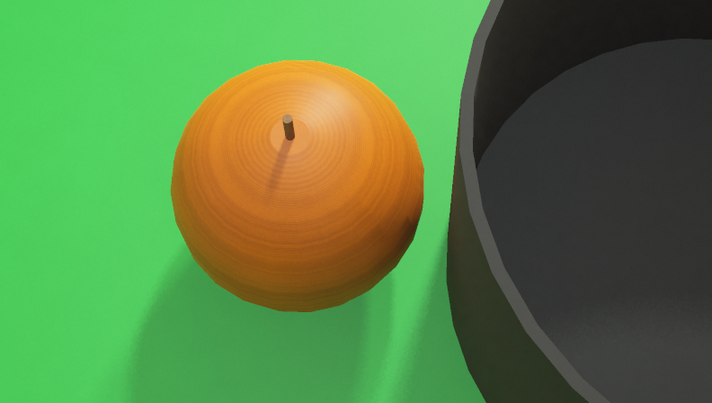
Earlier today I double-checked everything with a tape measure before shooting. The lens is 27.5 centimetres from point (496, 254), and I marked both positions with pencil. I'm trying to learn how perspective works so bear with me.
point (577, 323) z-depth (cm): 37.5
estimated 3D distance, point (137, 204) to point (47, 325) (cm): 5.3
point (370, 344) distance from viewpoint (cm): 37.9
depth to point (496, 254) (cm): 27.5
